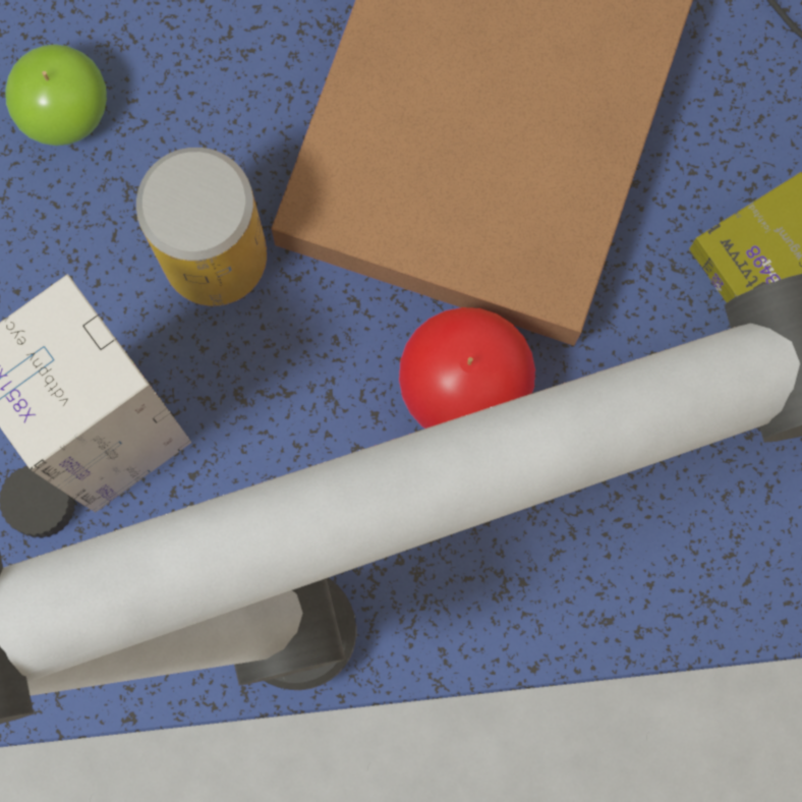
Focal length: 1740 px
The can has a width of 6.3 cm.
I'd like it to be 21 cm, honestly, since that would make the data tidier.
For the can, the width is 6.3 cm.
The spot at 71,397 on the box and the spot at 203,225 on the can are 14.6 cm apart.
